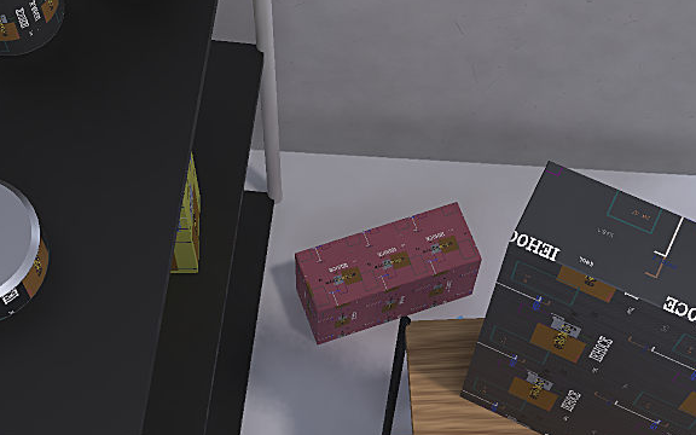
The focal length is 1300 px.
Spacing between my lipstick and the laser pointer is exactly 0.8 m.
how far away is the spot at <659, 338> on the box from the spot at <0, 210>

0.392 m

